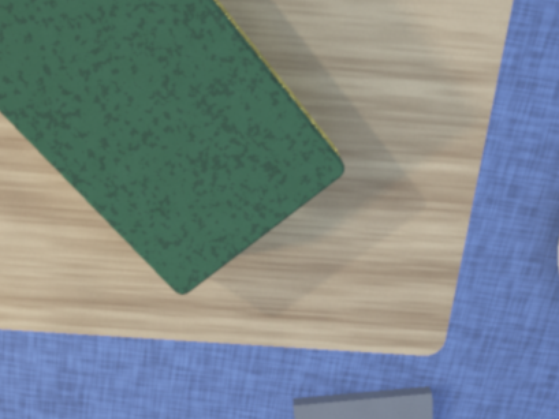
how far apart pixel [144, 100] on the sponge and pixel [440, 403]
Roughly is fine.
Roughly 18 cm in a straight line.
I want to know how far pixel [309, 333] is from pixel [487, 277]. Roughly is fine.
About 7 cm, straight-line.
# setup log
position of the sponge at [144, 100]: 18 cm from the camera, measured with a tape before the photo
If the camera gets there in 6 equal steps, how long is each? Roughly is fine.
That comes to 3 cm.
